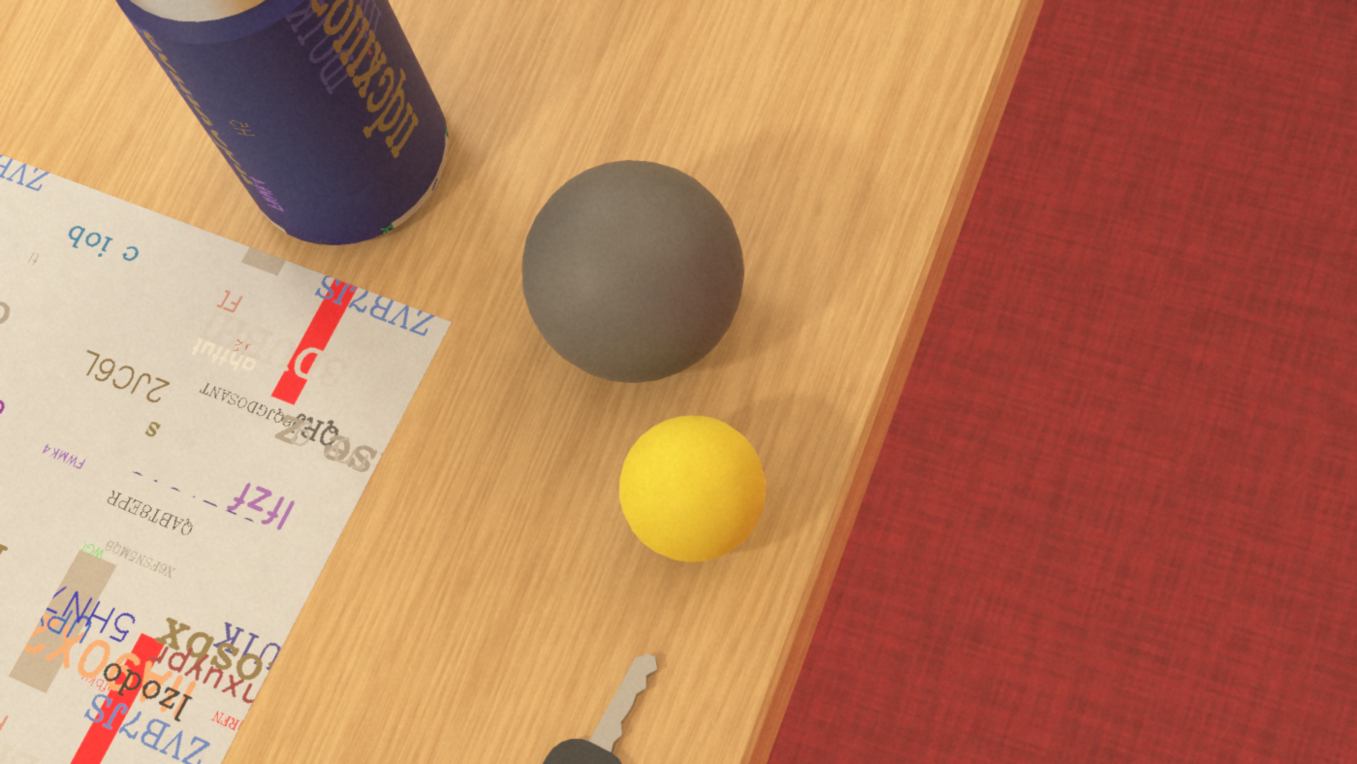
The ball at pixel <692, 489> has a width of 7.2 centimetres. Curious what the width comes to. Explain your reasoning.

Real size = 7.2 cm (your figure)
Answer: 7.2 cm
